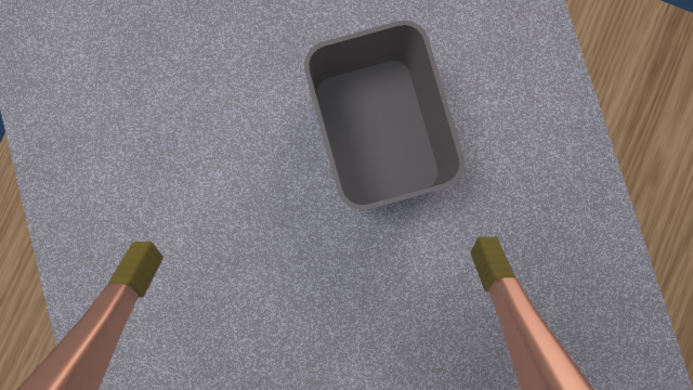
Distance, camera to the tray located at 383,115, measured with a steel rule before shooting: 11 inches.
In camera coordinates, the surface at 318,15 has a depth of 11.4 inches.
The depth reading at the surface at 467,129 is 11.1 inches.
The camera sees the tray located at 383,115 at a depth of 11 inches.
